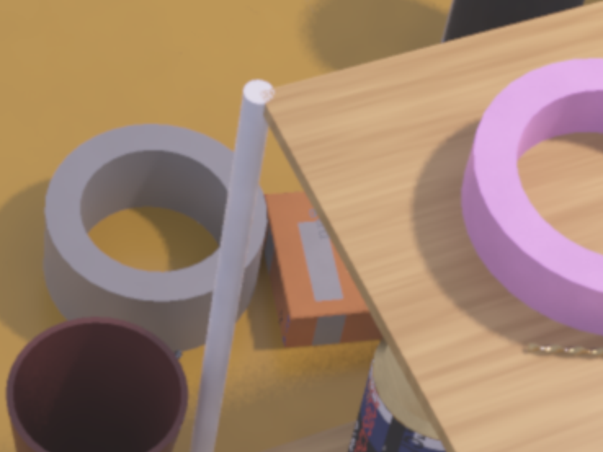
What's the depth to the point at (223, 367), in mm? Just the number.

860

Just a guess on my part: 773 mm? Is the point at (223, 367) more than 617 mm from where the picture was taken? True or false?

True

